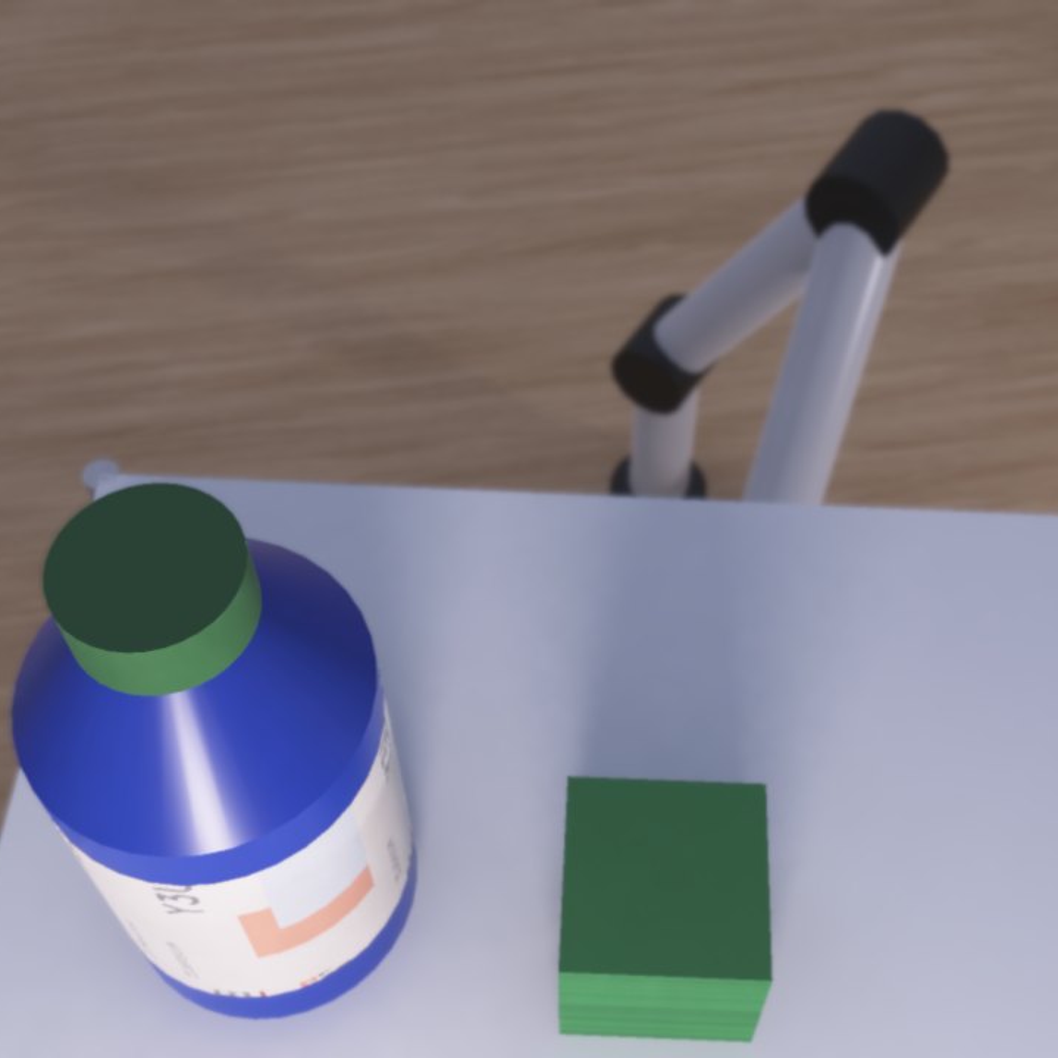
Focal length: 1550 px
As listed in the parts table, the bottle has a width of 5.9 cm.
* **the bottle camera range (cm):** 23.9
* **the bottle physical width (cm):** 5.9
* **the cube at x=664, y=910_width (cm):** 3.9
